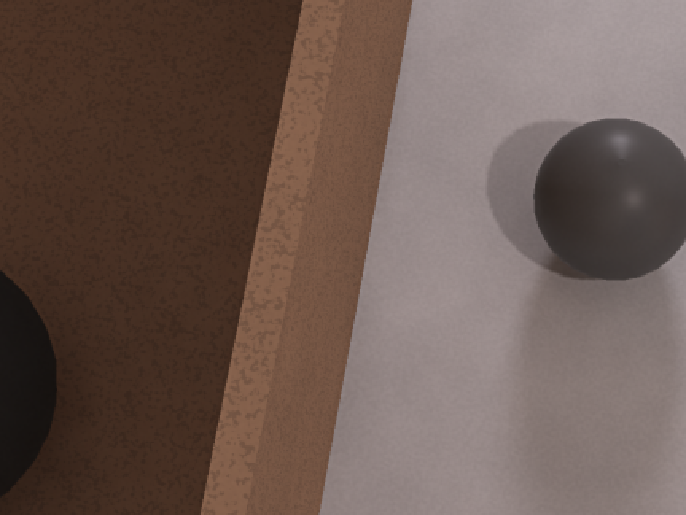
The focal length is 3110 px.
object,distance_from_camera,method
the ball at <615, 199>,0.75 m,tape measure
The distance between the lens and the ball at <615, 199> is 0.75 m.
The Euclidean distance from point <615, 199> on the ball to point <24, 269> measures 0.149 m.
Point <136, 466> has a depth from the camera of 0.758 m.
